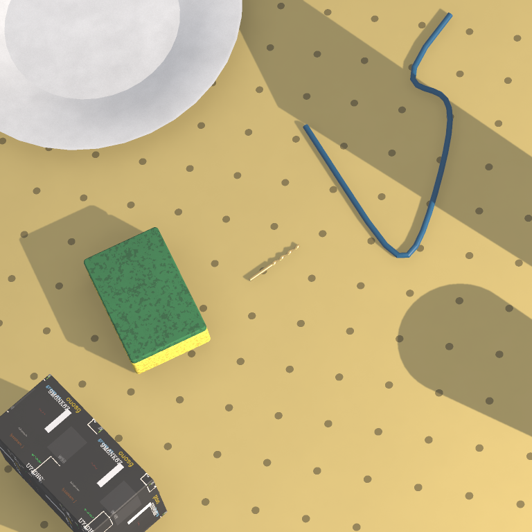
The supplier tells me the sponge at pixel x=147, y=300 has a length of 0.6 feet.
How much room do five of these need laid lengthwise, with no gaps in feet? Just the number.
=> 3
